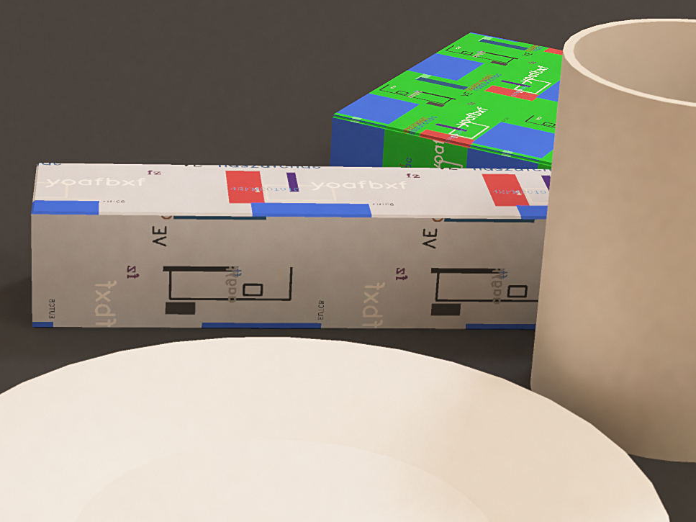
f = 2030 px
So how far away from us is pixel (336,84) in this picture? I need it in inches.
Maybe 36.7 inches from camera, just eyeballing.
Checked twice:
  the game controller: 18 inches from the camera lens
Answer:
36
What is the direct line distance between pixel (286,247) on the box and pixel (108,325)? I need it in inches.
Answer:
2.6
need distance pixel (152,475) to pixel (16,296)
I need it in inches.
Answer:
5.4
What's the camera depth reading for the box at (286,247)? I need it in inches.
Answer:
26.2
